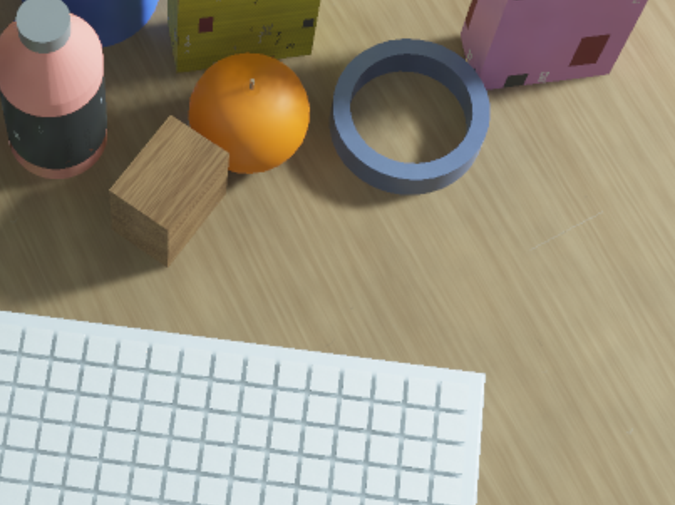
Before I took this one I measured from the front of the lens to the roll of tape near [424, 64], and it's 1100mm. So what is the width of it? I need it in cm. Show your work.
Depth = 110.0 cm (from the question)
Opposite edges: (339, 82), (478, 151)
Span in pixels = √((478 − 339)² + (151 − 82)²) = 155 px
Focal length ≈ 1710 px
True span = depth × span in pixels / focal length = 110.0 × 155 / 1710 = 10.0 cm
